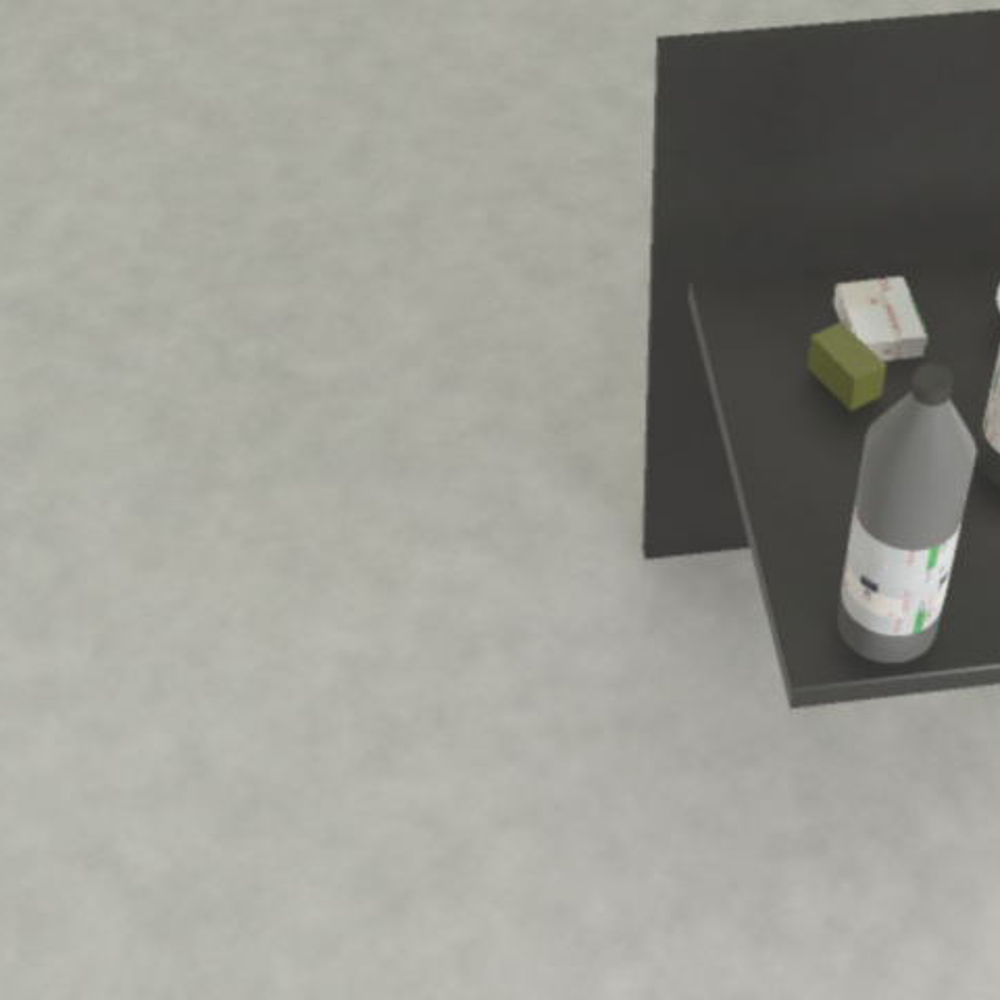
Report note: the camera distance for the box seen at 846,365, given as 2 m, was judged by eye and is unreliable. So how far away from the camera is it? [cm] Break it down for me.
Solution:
True span ~ 5.5 cm
Edge pixels: (826, 384), (866, 345)
Span in pixels = sqrt((866 - 826)**2 + (384 - 345)**2) = 56 px
Focal length ~ 1900 px
Depth = focal length * true span / span in pixels = 1900 * 5.5 / 56 = 186.6 cm
